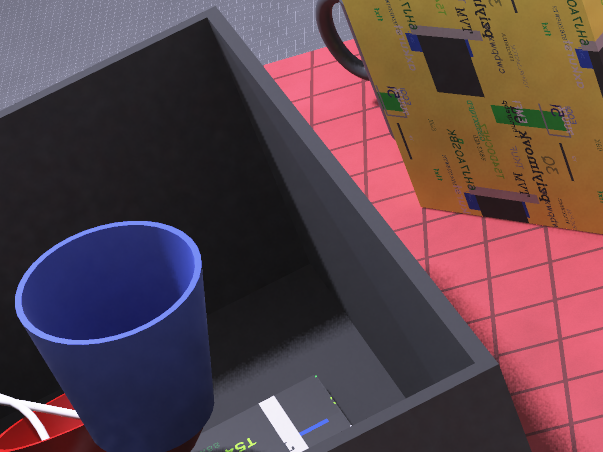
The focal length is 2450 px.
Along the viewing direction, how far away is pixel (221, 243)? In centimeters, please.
134 cm
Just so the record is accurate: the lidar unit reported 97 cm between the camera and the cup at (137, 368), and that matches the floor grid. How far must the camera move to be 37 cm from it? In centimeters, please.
60 cm
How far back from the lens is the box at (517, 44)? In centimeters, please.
114 cm
